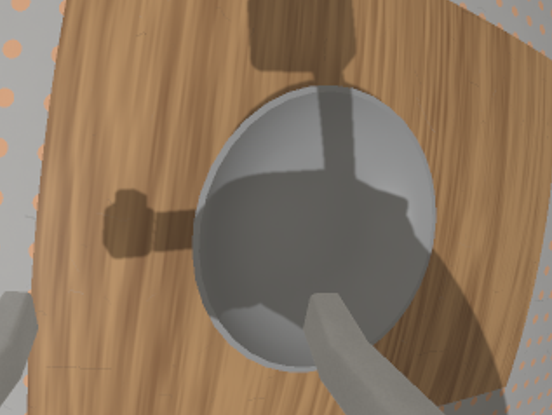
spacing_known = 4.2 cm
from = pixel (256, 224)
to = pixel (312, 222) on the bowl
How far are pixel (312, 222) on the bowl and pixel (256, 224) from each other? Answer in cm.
4.2 cm

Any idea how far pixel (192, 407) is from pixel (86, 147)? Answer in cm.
19.2 cm

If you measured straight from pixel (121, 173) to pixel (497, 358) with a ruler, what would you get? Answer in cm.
44 cm

